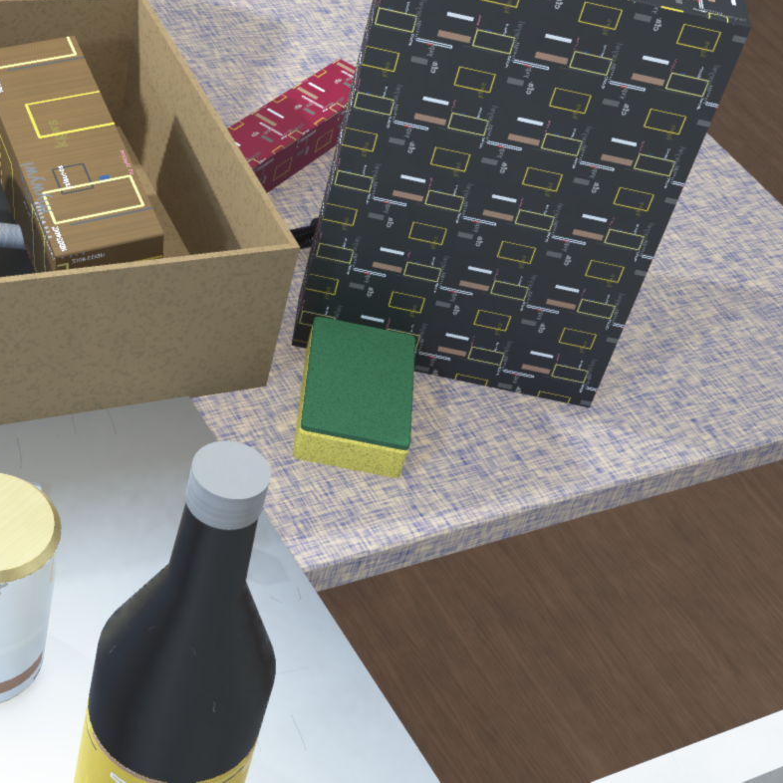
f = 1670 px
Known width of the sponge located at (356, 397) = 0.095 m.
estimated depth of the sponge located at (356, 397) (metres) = 1.401
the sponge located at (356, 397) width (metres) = 0.095
